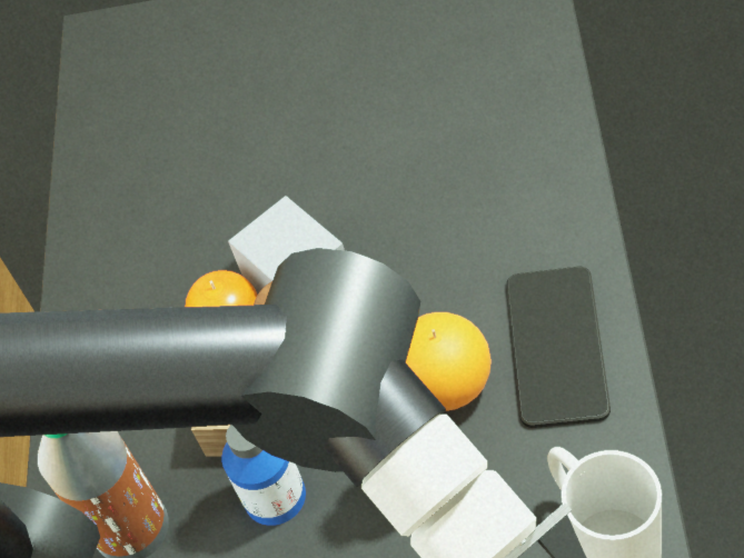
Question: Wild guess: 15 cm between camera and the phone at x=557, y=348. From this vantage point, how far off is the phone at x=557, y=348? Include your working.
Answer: Actual size ~ 7.4 cm
Opposite edges: (514, 352), (600, 342)
Apparent size = sqrt((600 - 514)**2 + (352 - 342)**2) = 87 px
Focal length ~ 1450 px
Depth = focal length * actual size / apparent size = 1450 * 7.4 / 87 = 123.3 cm
